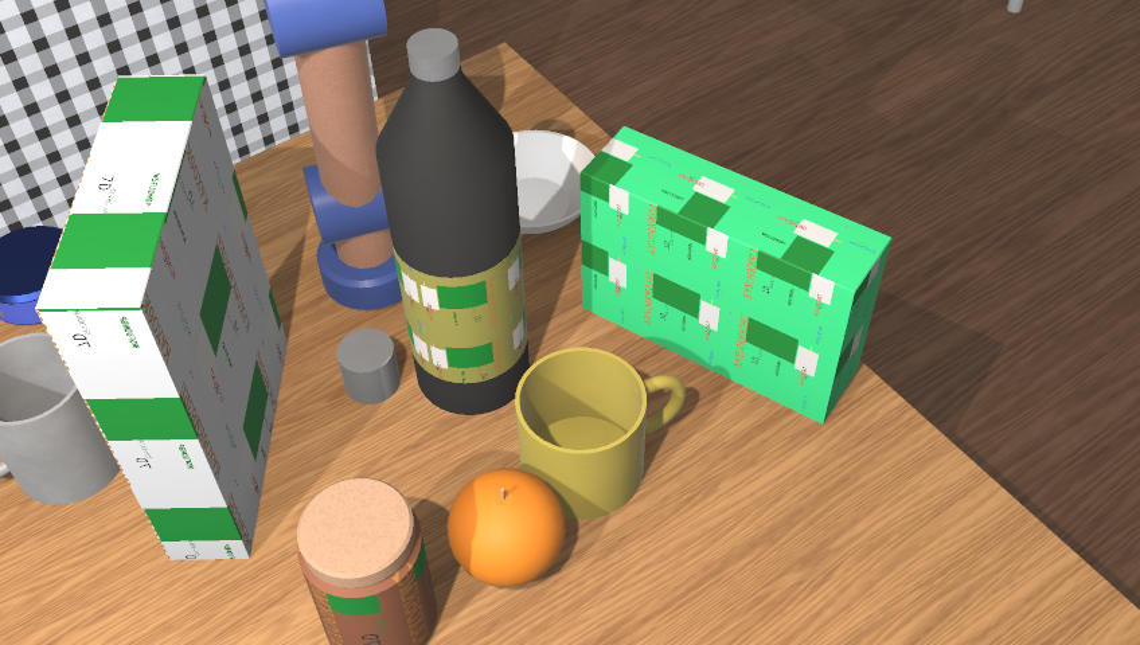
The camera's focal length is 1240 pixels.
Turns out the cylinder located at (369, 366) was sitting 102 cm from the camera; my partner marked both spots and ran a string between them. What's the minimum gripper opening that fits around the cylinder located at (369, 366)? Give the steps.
Depth ≈ 102.0 cm (your figure)
Edge pixels: (341, 371), (395, 361)
Size in the image = √((395 − 341)² + (371 − 361)²) = 55 px
Real size = depth × size in the image / focal length = 102.0 × 55 / 1240 = 4.5 cm
